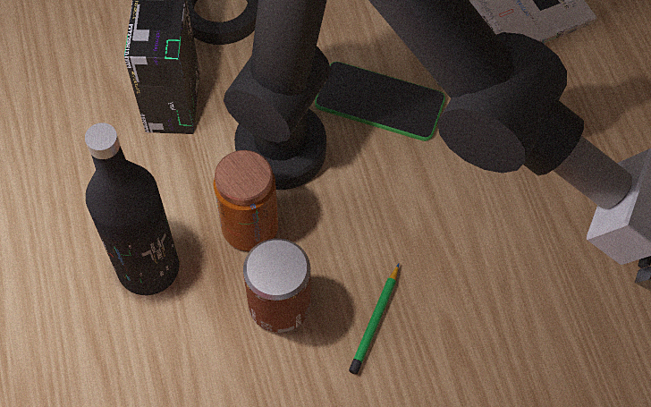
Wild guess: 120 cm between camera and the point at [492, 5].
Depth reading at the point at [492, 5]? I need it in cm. Around 138.9 cm.
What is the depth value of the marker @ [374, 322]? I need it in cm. 117.4 cm or so.
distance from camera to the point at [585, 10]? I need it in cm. 138.7 cm or so.
